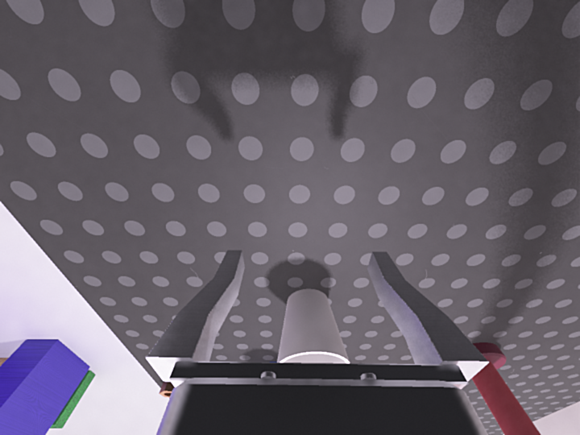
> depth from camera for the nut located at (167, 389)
44.6 centimeters
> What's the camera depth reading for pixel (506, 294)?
30.2 centimeters
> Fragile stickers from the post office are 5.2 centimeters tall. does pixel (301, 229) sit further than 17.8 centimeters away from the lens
Yes
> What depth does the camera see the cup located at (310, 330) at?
23.7 centimeters
